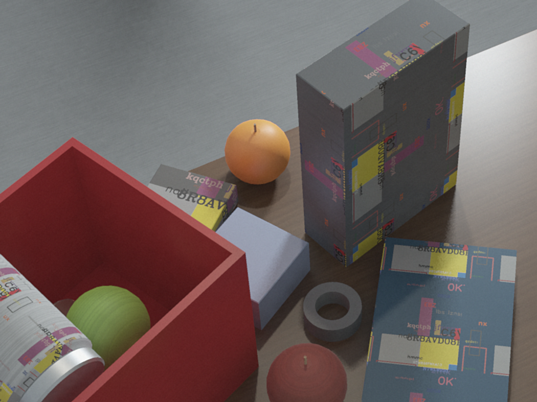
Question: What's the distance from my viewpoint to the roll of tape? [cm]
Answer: The depth is 116.5 cm.

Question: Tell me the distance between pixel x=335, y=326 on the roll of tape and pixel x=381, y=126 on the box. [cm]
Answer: About 18.8 cm apart.

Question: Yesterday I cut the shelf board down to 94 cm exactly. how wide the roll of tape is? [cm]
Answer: About 5.3 cm across.

